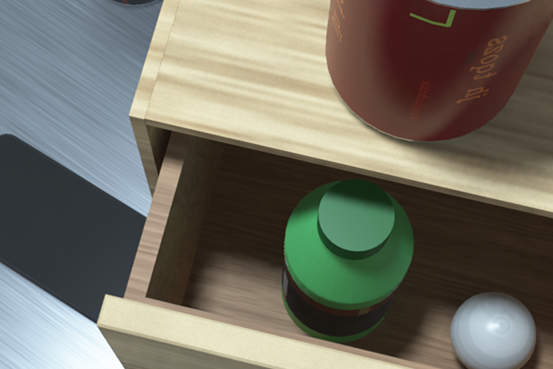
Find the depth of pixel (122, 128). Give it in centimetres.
~75.8 centimeters

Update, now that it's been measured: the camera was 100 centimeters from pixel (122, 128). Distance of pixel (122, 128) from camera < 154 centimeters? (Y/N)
Y

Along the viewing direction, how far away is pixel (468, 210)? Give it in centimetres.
~75.2 centimeters

